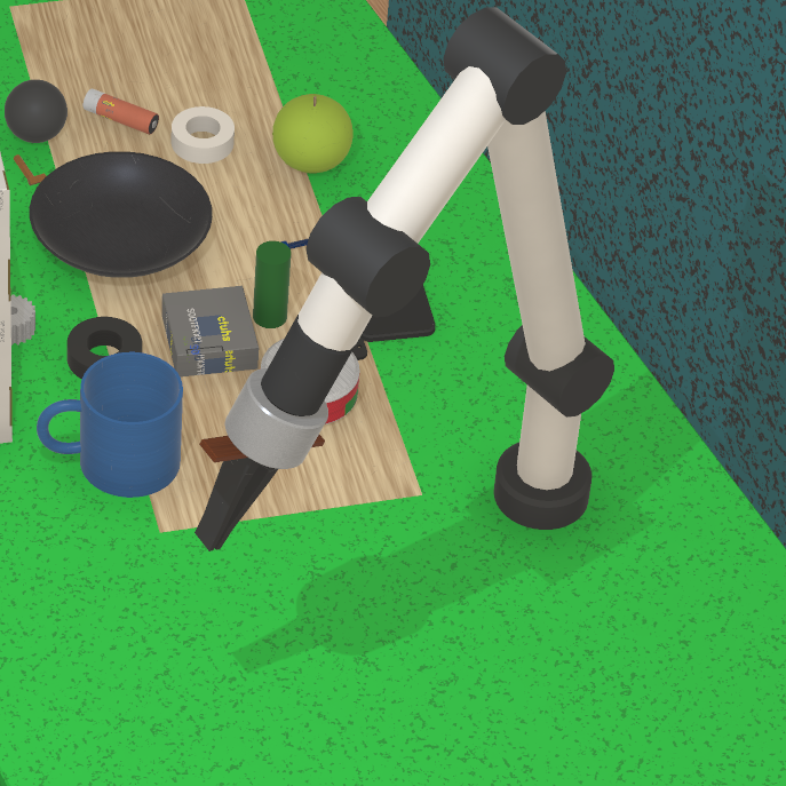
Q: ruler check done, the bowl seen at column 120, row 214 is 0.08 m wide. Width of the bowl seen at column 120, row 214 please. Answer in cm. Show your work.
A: Actual span = 8.0 cm (from the question)
No estimate is needed, so the answer is 8.0 cm.
